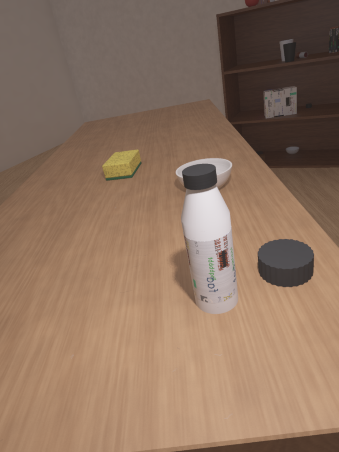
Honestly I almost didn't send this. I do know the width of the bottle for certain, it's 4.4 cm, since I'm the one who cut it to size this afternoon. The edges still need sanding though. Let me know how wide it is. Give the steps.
Actual size: about 4.4 cm (from the question)
There's nothing to calculate: the width is 4.4 cm.
